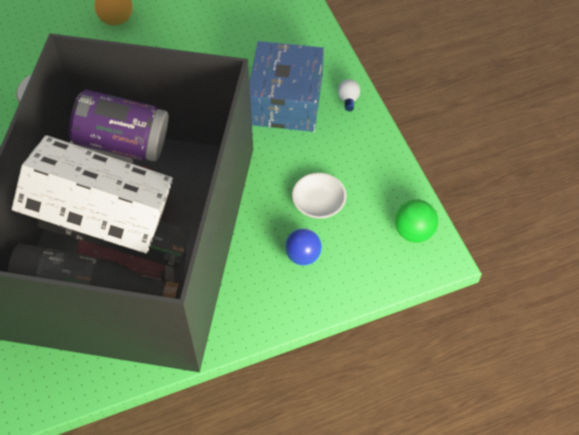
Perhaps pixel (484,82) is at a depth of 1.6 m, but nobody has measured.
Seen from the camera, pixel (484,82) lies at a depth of 2.52 m.
